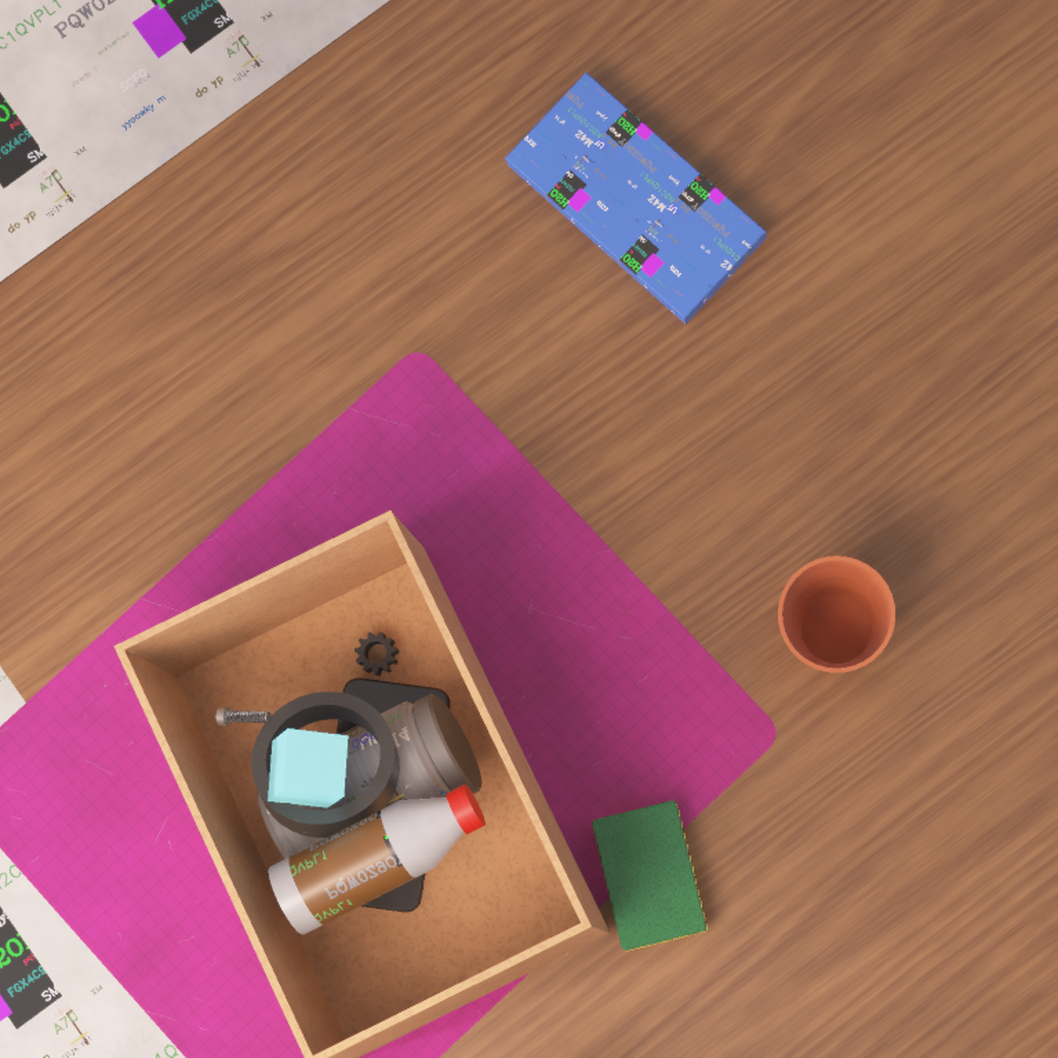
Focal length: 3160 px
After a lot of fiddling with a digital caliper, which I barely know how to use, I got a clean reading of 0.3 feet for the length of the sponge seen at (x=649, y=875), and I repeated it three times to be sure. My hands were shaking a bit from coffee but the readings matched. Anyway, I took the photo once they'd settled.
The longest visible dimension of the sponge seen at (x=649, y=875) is 0.3 feet.
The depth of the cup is 7.2 feet.
